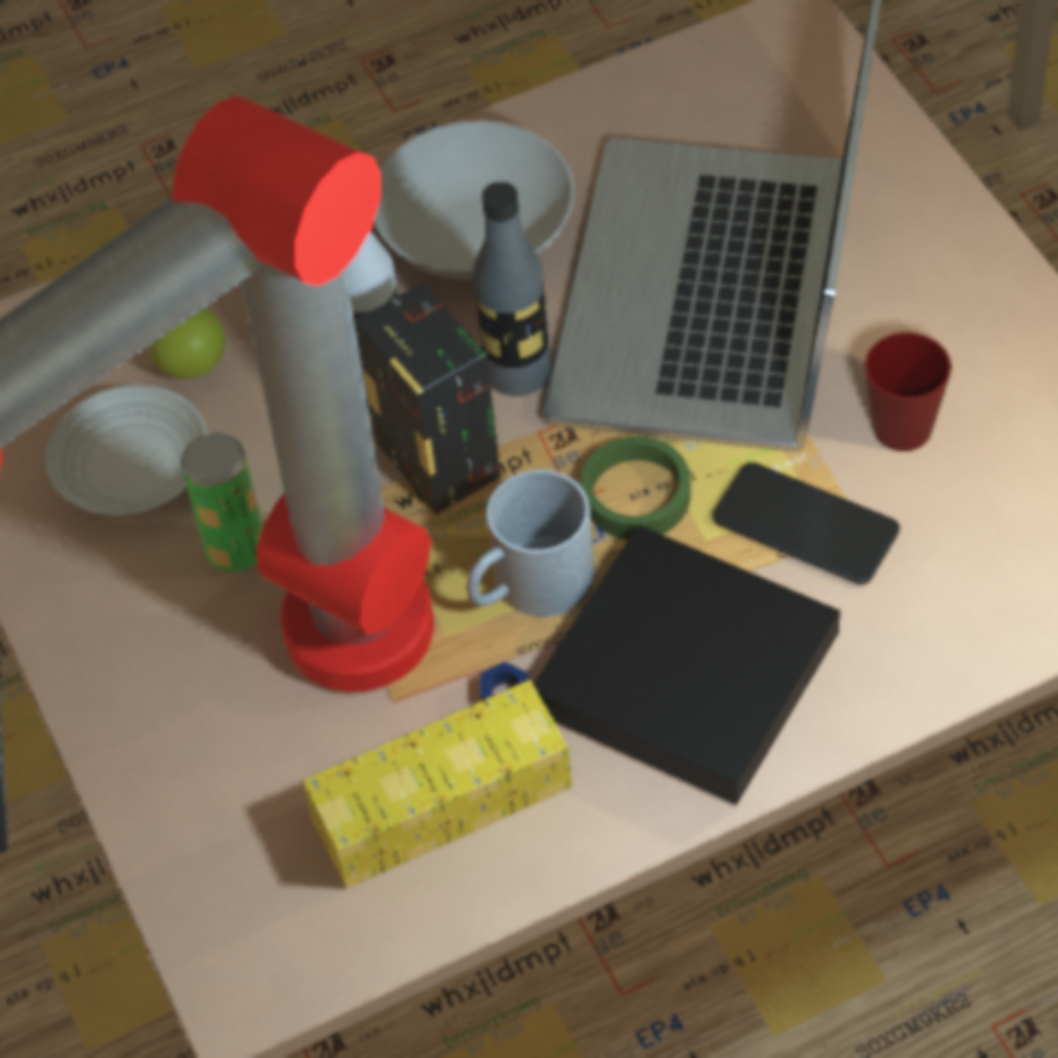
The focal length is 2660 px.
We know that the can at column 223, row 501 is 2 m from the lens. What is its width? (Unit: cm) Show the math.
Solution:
Depth ≈ 200.0 cm, as given
Opposite edges: (195, 510), (255, 495)
Apparent span = √((255 − 195)² + (510 − 495)²) = 62 px
True span = depth × apparent span / focal length = 200.0 × 62 / 2660 = 4.7 cm
